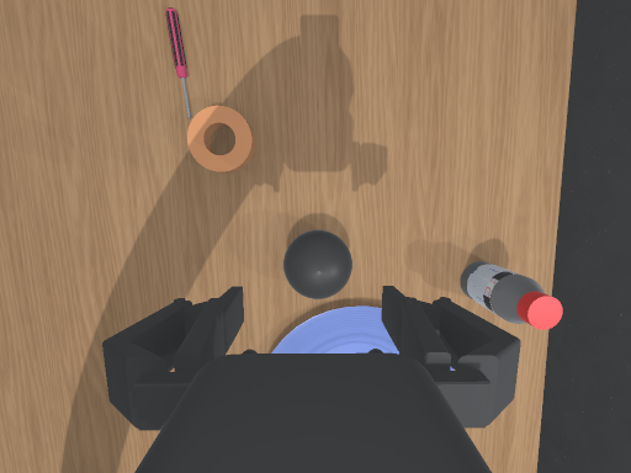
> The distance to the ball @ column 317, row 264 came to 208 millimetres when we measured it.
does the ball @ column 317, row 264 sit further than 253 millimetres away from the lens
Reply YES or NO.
NO
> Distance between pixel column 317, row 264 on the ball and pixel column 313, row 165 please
90 millimetres
